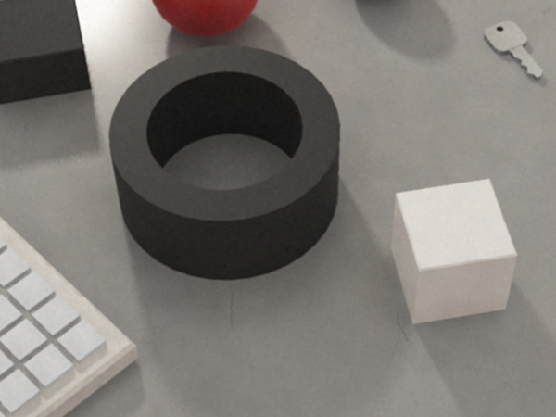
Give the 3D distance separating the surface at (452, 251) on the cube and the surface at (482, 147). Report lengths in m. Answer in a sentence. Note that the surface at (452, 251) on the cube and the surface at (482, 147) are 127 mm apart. The stated value is 0.127 m.
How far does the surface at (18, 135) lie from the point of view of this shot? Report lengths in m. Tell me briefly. 0.799 m from the camera.
